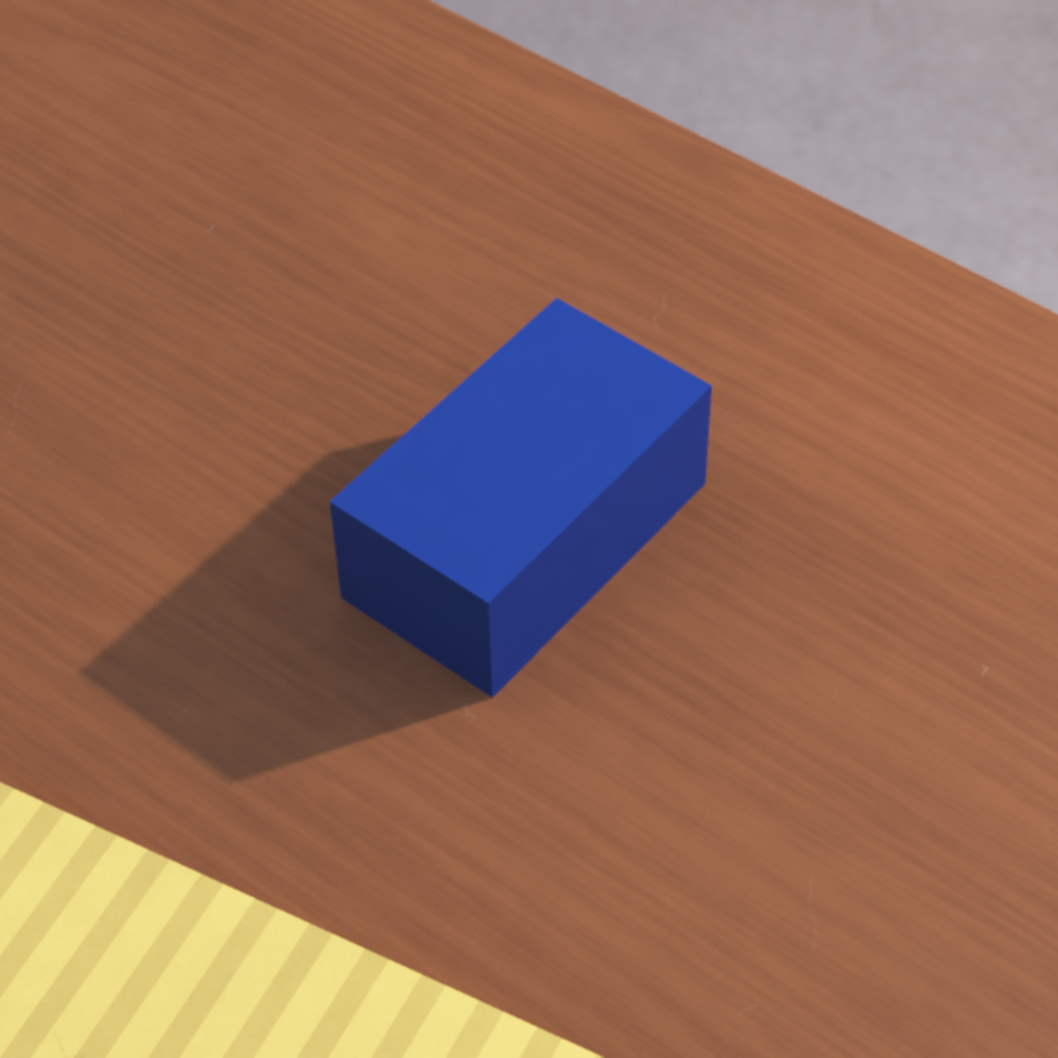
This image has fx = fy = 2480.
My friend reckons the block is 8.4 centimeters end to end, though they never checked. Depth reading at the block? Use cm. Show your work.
Physical size ≈ 6.4 cm
Edge pixels: (384, 626), (656, 354)
Size in the image = √((656 - 384)² + (626 - 354)²) = 385 px
Depth = focal length × physical size / size in the image = 2480 × 6.4 / 385 = 41.2 cm
